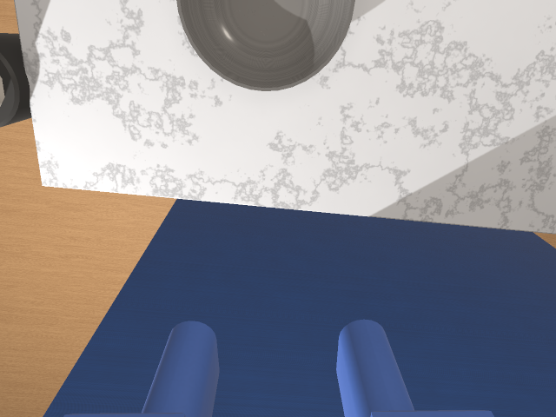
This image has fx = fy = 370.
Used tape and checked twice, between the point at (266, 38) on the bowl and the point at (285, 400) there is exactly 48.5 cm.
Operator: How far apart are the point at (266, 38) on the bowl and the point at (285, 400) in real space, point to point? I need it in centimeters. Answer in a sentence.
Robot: The answer is 48.5 cm.
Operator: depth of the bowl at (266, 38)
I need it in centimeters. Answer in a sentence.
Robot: The camera is 35.7 cm from the bowl at (266, 38).
